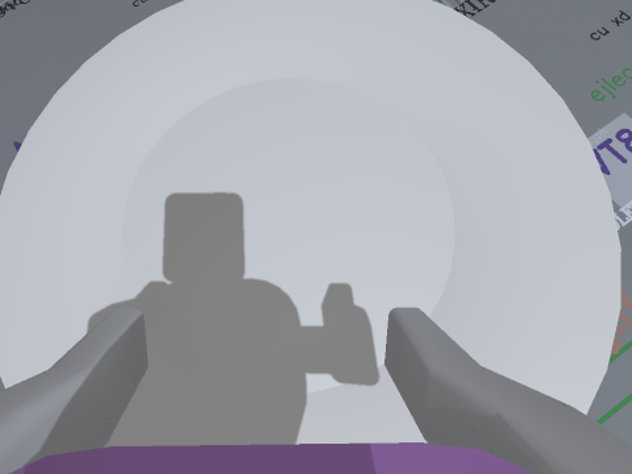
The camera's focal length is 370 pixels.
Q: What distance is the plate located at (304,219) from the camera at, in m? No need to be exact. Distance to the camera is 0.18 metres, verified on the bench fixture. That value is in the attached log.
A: 0.18 metres
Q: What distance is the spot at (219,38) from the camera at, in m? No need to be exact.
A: 0.2 metres
